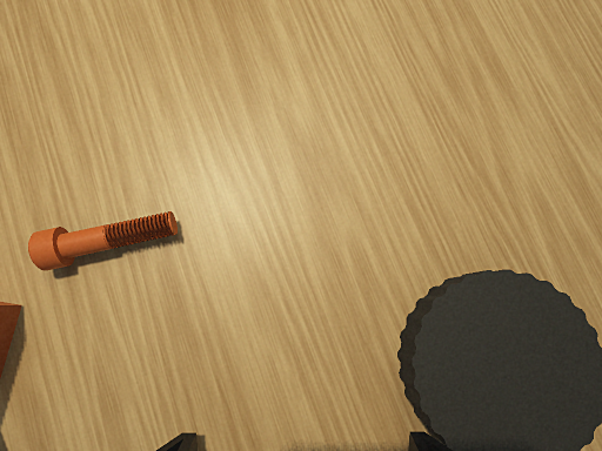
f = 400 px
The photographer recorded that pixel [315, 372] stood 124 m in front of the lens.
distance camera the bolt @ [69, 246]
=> 120 millimeters
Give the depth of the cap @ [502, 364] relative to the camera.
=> 111 millimeters
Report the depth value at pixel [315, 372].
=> About 124 millimeters, going by the photo. Is 124 m a typo?
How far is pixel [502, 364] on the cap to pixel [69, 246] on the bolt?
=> 130 millimeters
